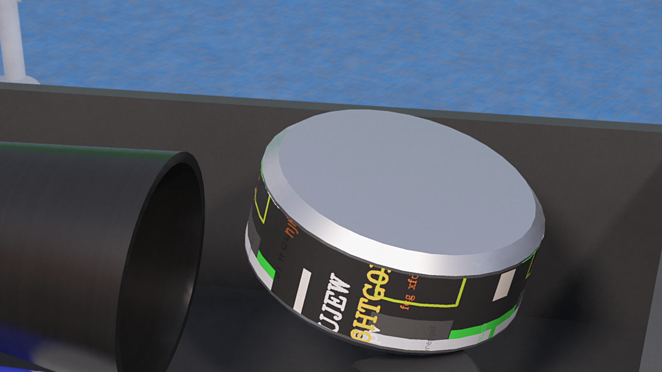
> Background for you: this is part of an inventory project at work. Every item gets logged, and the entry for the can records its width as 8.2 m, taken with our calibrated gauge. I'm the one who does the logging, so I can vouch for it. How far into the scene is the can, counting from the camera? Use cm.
42.9 centimeters
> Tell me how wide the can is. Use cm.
I think there's been a mix-up: it looks like 8.2 centimeters, not 8.2 m.
